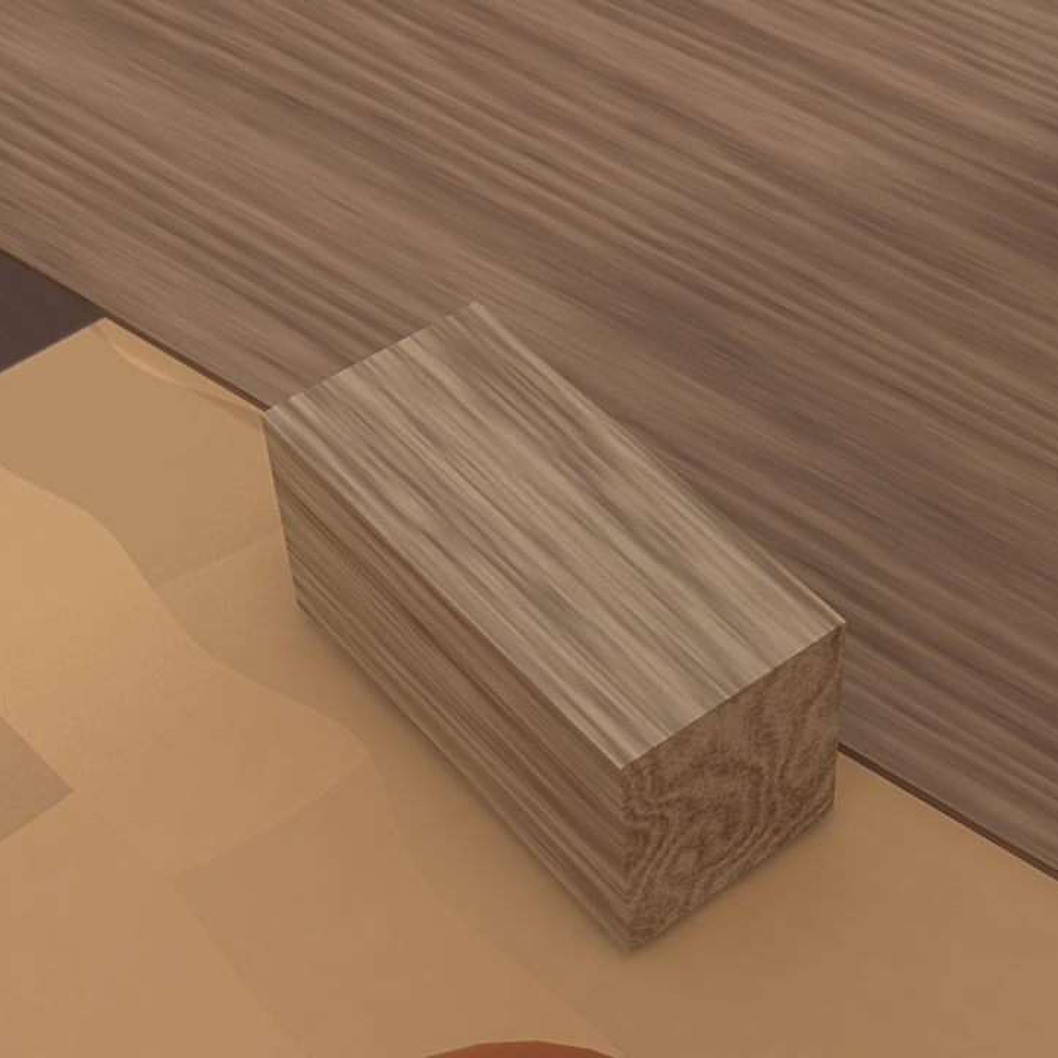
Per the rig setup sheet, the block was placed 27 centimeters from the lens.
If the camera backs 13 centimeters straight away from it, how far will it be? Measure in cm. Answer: That comes to 40 centimeters.
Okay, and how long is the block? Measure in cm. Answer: It's 8.3 centimeters long.
